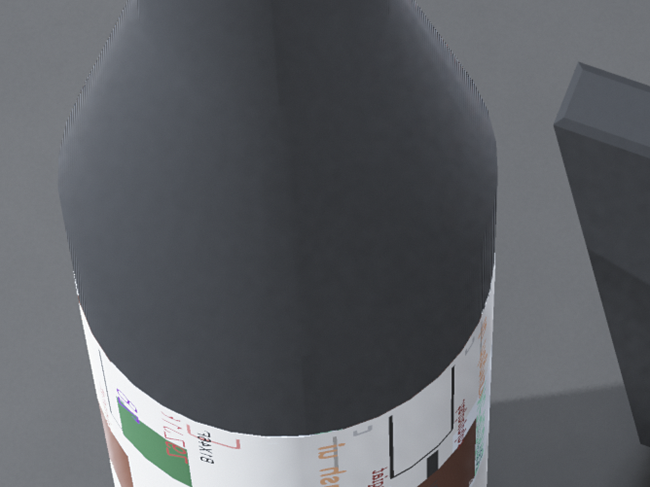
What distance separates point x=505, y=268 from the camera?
~22.6 in.
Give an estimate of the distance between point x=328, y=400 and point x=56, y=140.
~7.2 in.
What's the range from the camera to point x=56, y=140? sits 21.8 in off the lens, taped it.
21.8 in.
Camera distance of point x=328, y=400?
~15.5 in.
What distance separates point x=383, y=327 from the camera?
~15.1 in.
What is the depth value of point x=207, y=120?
~14.2 in.
